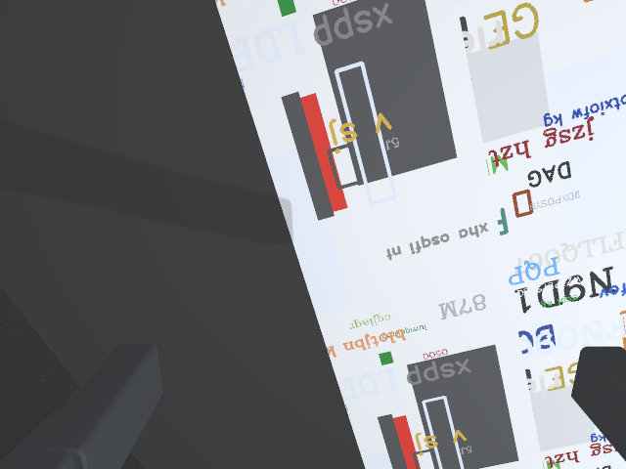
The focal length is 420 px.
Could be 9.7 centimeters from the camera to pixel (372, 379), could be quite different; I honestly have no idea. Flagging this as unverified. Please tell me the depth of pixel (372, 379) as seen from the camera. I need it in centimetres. 17.7 centimeters
